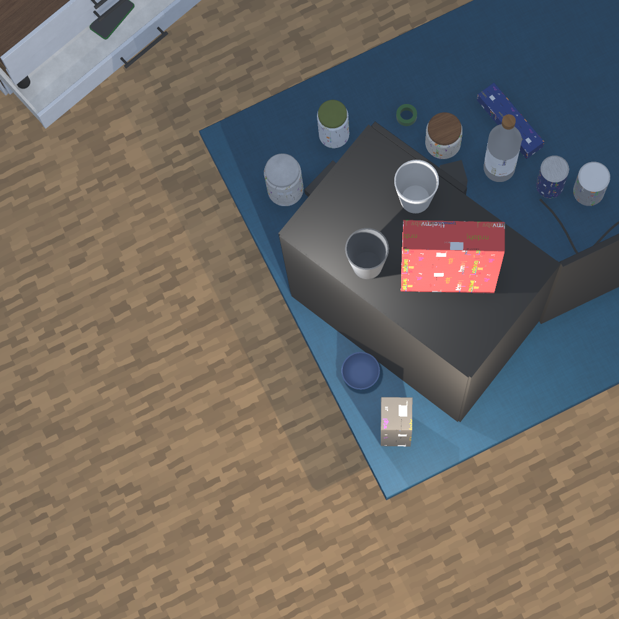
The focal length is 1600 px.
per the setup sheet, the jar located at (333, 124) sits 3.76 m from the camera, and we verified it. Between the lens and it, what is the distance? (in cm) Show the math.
Depth = 376.0 cm, as given
So the depth is 376.0 cm.
